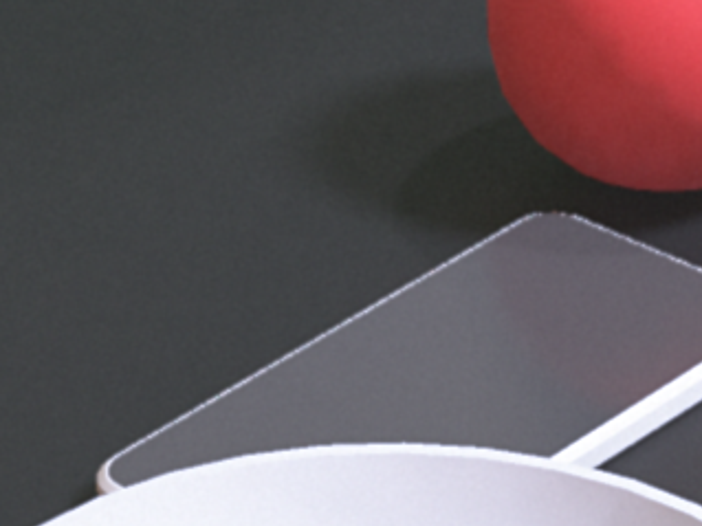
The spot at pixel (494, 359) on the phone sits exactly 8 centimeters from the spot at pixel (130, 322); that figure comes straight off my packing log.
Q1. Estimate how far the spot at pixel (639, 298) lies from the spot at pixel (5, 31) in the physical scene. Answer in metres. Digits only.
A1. 0.192

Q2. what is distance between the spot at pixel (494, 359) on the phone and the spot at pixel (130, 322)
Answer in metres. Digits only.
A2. 0.08

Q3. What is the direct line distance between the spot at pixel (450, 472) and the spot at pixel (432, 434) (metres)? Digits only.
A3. 0.069

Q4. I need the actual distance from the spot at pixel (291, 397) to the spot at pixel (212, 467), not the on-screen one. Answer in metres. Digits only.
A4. 0.086

